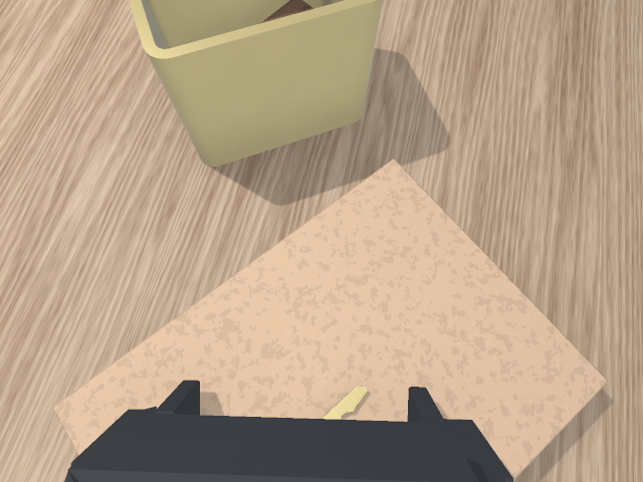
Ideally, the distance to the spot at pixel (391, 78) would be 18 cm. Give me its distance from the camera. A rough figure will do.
roughly 26 cm

